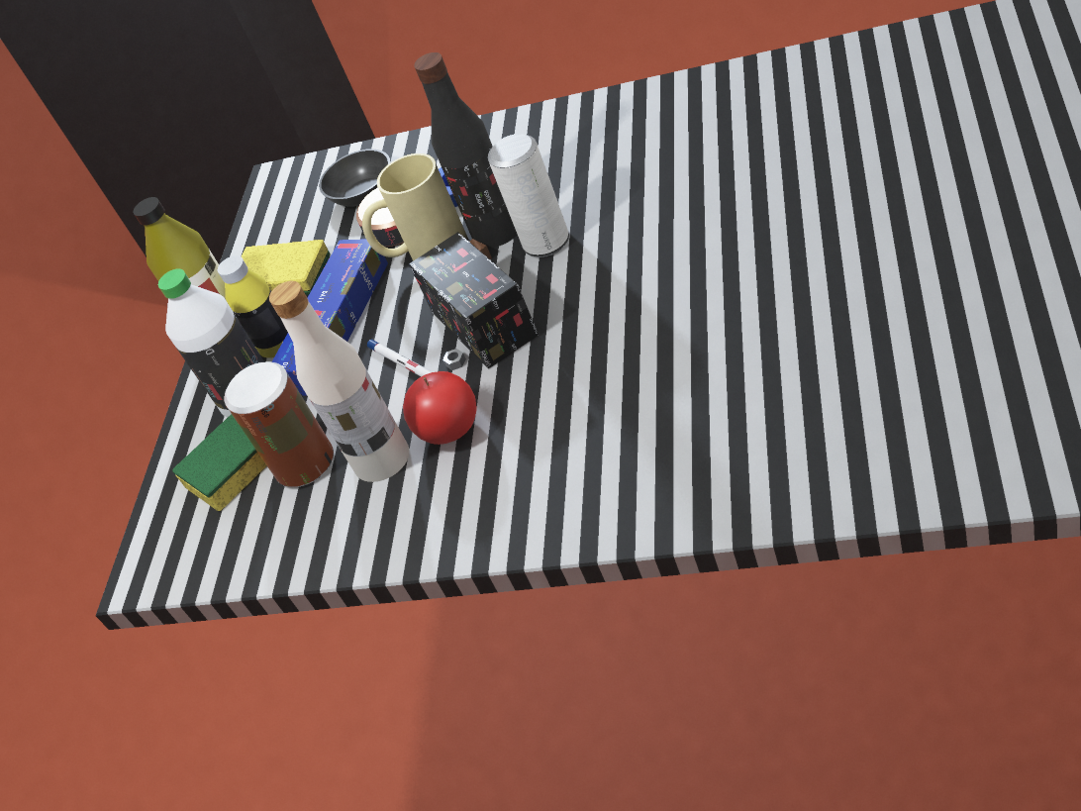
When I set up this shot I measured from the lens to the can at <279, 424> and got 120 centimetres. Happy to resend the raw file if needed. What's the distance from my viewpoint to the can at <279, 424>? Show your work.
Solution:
Distance = 120.0 cm, as given
No estimate is needed, so the answer is 120.0 cm.
